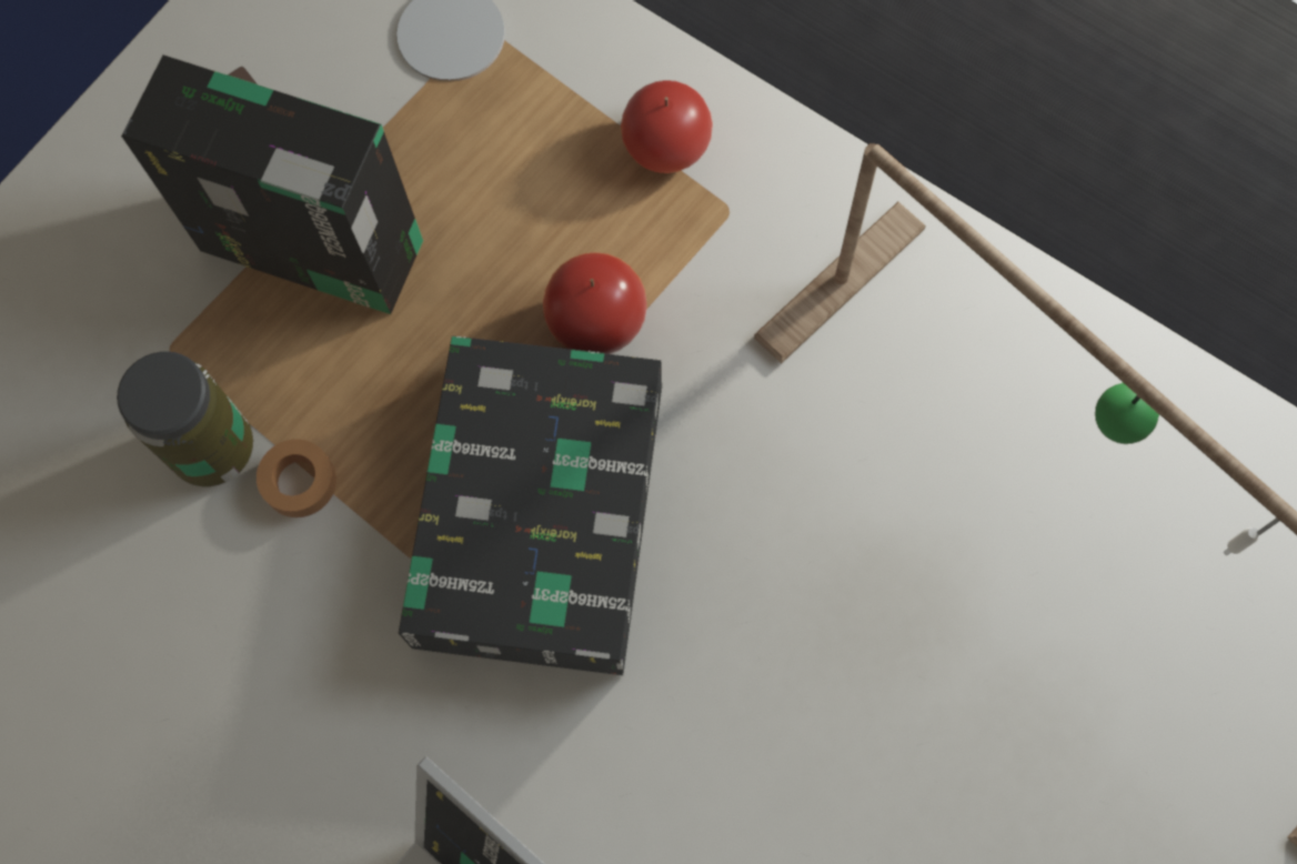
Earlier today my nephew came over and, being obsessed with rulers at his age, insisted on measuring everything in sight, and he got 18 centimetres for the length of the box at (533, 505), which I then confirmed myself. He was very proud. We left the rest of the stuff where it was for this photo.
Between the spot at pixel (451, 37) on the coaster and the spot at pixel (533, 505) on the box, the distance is 34 centimetres.
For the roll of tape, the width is 5 centimetres.
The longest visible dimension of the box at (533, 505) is 18 centimetres.
